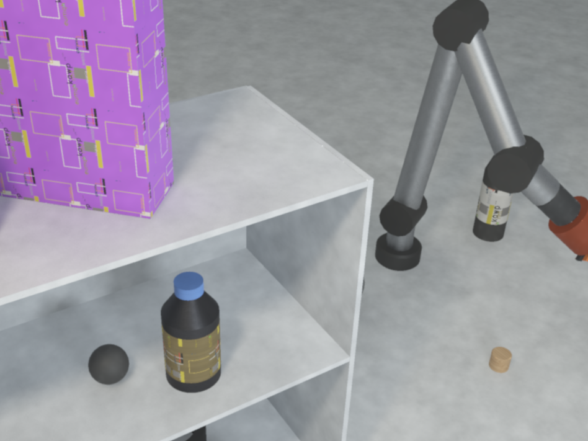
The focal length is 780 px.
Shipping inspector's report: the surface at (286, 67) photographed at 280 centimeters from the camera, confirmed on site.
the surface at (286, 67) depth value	280 centimeters
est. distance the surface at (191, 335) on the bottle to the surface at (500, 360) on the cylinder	77.3 centimeters
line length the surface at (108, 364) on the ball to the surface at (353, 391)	60.8 centimeters
